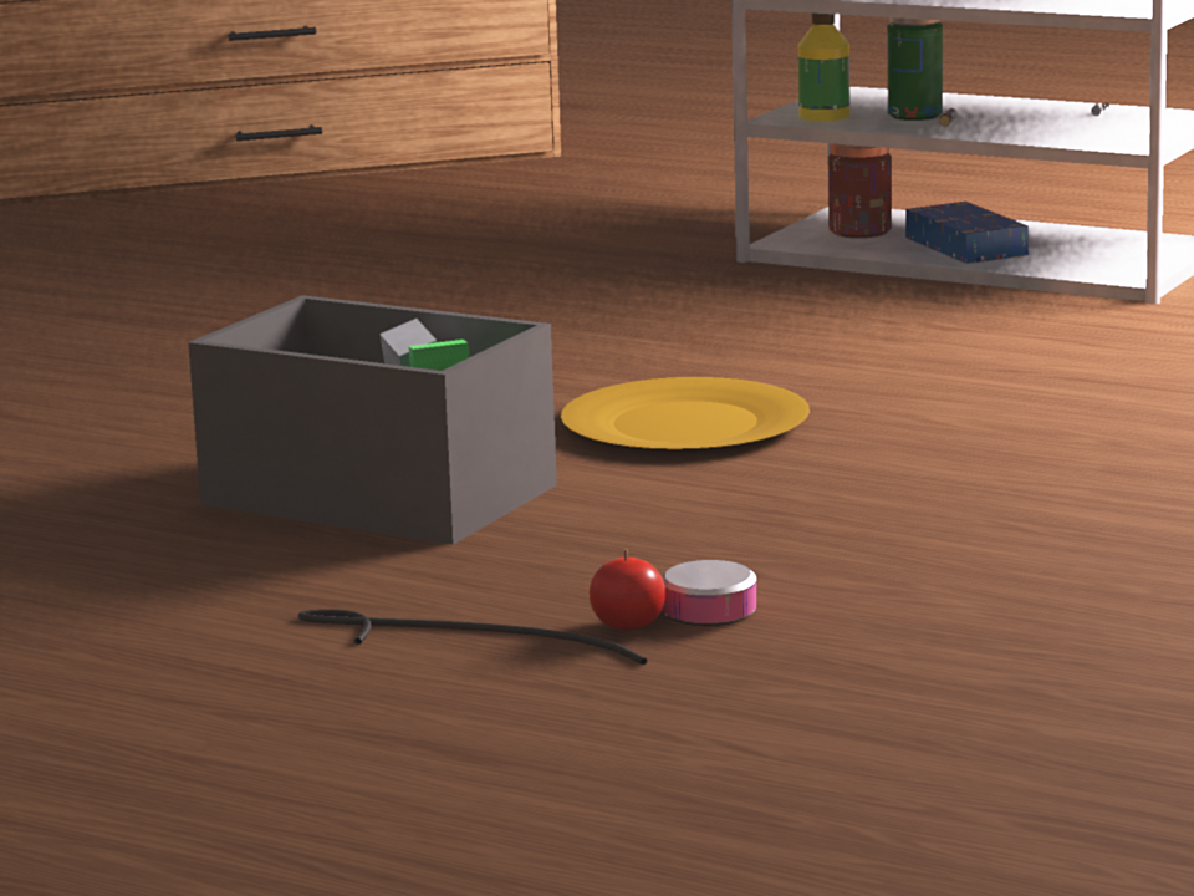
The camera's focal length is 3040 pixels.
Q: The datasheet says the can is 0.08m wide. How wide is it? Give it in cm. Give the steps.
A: True span ≈ 8.0 cm, as given
There's nothing to calculate: the width is 8.0 cm.
